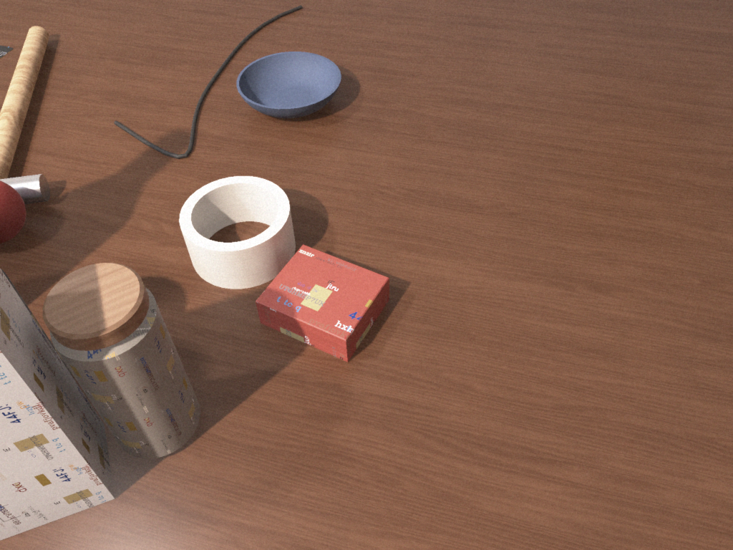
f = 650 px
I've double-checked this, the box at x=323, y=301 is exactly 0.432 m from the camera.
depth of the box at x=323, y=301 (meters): 0.432
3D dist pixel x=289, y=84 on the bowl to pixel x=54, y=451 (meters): 0.433
